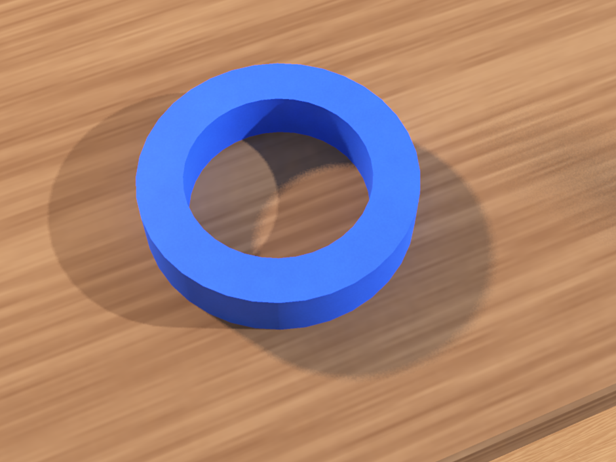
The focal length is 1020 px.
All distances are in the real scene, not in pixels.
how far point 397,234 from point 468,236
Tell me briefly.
Straight-line distance, point 397,234 to point 468,236: 4.2 cm.
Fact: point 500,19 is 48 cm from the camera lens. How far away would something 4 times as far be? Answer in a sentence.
It works out to 192 cm.
